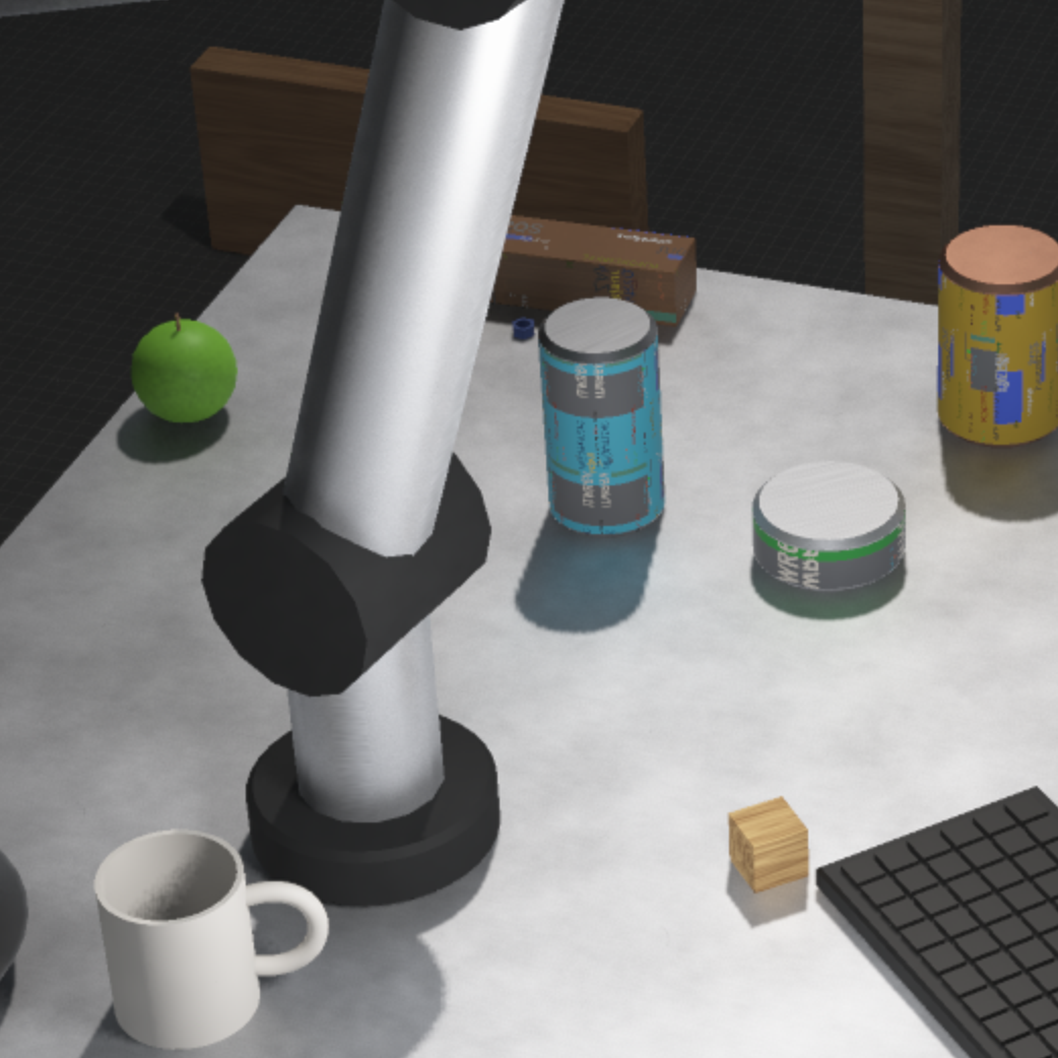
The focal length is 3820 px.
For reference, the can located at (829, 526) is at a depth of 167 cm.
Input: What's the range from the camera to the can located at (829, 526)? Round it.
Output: That's 167 cm.
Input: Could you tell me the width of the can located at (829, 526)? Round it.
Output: 7 cm wide.
